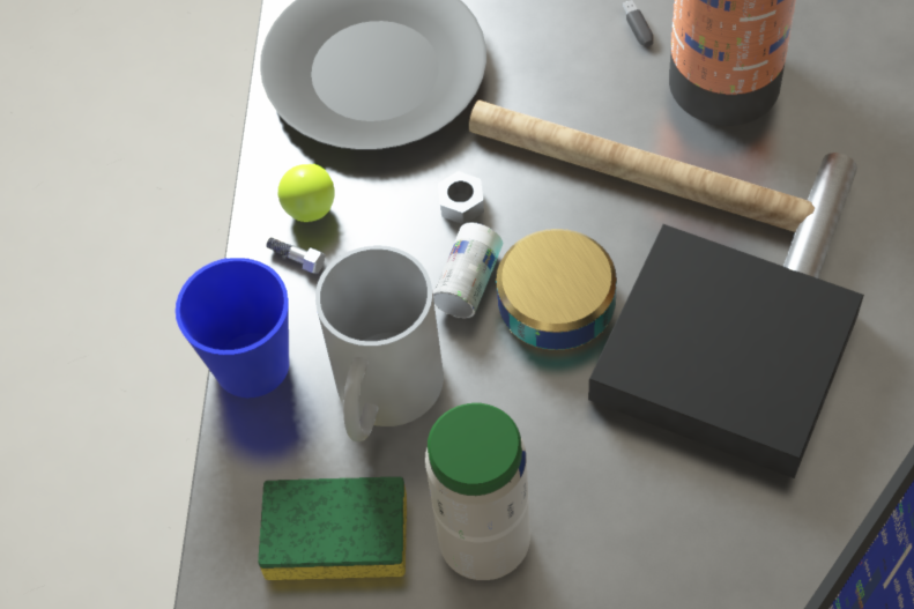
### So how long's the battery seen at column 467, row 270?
6.7cm

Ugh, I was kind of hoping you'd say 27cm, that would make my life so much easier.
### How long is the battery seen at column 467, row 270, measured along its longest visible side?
6.7cm

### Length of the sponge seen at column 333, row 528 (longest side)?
9.4cm

